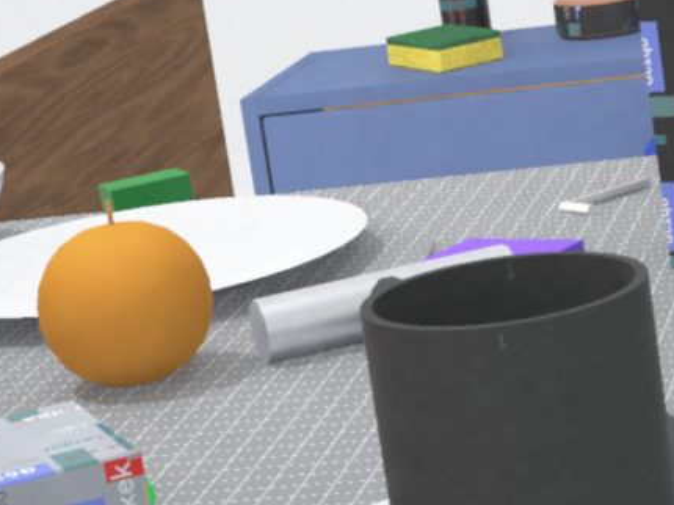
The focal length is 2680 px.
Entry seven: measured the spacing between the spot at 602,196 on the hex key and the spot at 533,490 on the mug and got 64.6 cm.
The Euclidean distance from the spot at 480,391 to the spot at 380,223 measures 67.5 cm.
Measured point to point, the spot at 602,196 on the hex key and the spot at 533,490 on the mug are 64.6 cm apart.
